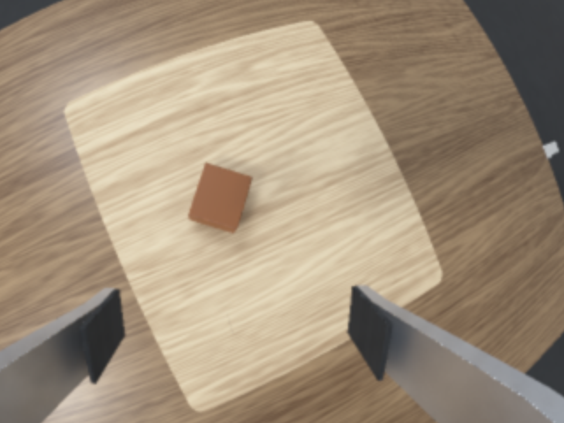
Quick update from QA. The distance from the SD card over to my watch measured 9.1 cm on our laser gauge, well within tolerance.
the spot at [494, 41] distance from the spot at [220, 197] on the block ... 205.4 cm
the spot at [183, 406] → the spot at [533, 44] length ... 255 cm
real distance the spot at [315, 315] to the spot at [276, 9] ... 30.9 cm
